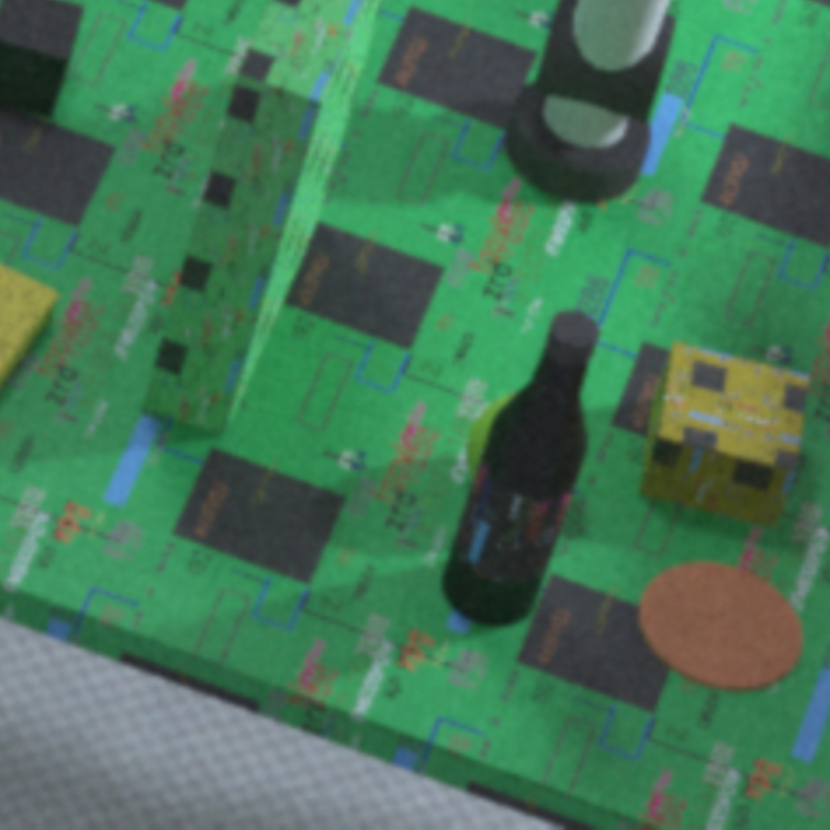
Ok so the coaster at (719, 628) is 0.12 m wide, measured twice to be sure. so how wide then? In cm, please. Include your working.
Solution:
Physical size = 12.0 cm (given)
So the width is 12.0 cm.
